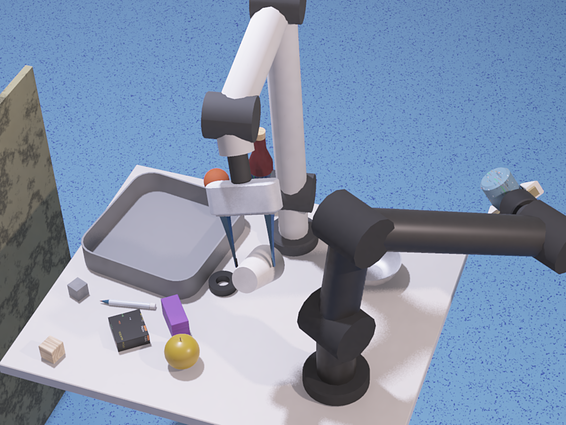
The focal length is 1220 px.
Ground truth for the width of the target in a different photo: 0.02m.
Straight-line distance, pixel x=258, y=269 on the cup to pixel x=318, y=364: 0.29m.
